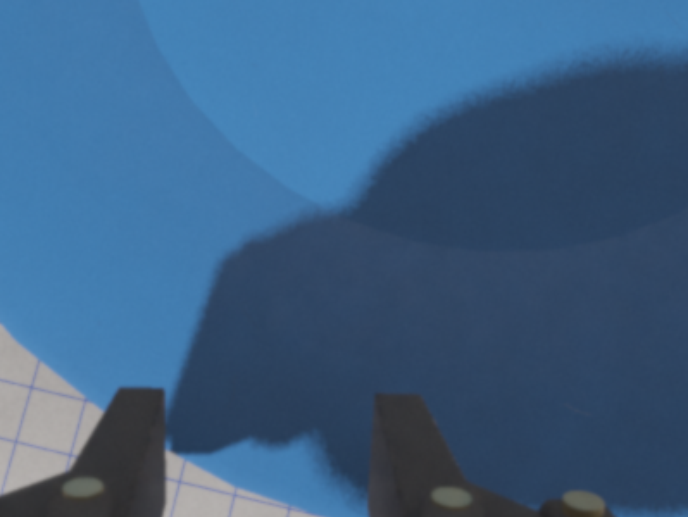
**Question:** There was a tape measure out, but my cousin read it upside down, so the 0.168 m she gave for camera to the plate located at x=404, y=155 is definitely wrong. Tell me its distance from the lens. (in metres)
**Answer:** 0.197 m

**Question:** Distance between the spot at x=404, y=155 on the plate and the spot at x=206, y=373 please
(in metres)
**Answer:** 0.061 m

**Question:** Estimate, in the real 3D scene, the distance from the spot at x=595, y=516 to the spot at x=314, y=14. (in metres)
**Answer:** 0.127 m

